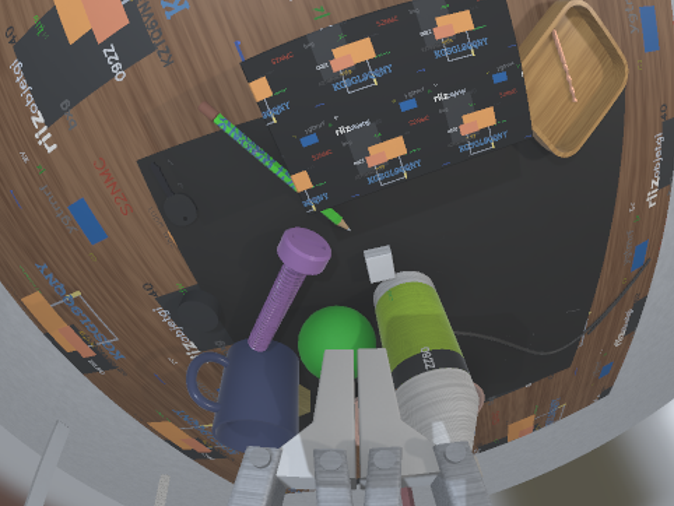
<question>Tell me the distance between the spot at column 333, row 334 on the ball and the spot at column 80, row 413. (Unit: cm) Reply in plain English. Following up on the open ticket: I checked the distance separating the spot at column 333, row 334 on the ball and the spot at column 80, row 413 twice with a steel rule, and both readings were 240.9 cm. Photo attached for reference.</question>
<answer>Straight line: 240.9 cm.</answer>
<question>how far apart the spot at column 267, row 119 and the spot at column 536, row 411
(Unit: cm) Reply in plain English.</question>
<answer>Straight line: 56.6 cm.</answer>
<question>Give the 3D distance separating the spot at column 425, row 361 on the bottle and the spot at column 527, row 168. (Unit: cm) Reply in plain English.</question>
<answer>15.7 cm</answer>
